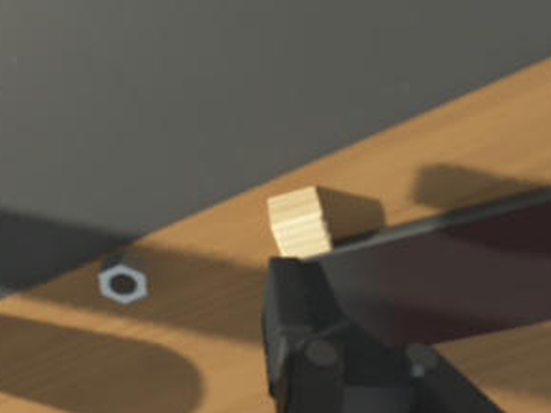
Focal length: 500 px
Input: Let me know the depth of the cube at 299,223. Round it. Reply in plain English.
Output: The camera sees the cube at 299,223 at a depth of 0.19 metres.
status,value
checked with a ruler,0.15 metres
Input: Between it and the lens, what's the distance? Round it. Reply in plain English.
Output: The depth at the cube at 299,223 is 0.15 metres.
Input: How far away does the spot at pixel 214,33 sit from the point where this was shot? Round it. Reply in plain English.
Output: Seen from the camera, the spot at pixel 214,33 lies at a depth of 0.13 metres.
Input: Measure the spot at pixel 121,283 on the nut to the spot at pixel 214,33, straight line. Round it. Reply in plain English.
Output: From the spot at pixel 121,283 on the nut to the spot at pixel 214,33 it is 0.09 metres.
